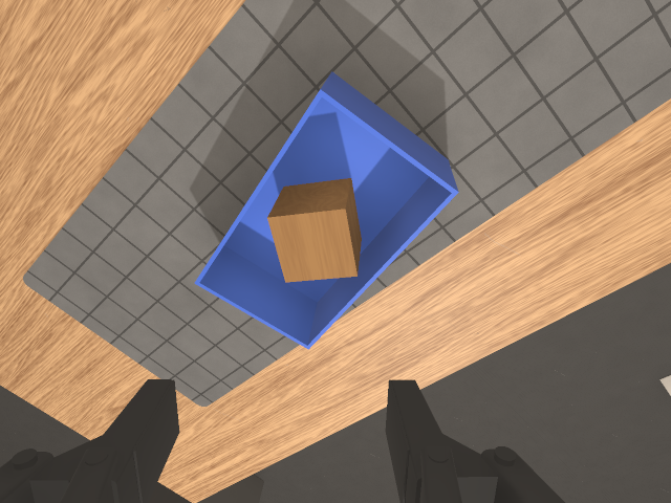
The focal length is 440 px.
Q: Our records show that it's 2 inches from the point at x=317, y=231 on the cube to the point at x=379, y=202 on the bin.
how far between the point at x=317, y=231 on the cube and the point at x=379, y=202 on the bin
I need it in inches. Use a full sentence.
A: Taking depth into account, the point at x=317, y=231 on the cube and the point at x=379, y=202 on the bin are 2 inches apart.
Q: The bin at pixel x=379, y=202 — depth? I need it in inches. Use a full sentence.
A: The z-distance from the camera to the bin at pixel x=379, y=202 is 10.1 inches.
